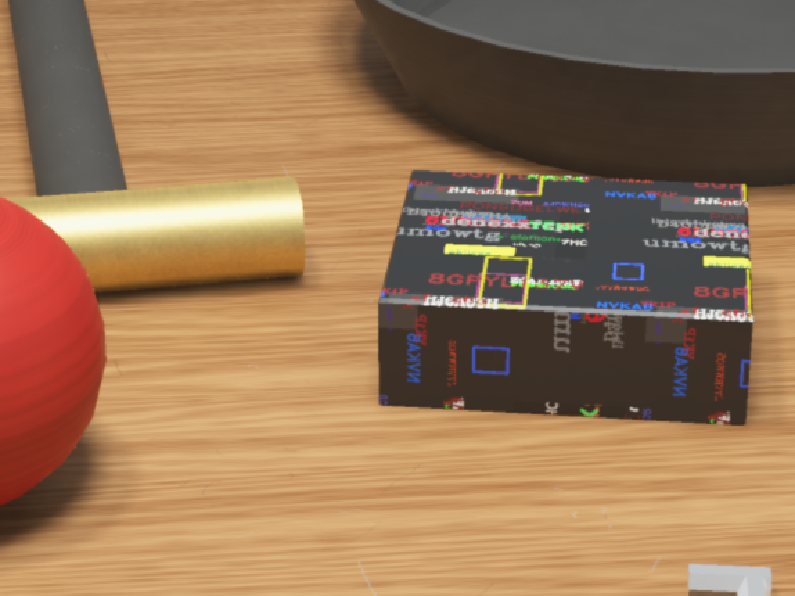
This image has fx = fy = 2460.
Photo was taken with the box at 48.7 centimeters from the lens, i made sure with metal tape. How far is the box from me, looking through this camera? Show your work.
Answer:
Distance: about 48.7 cm (from the question)
No estimate is needed, so the answer is 48.7 cm.
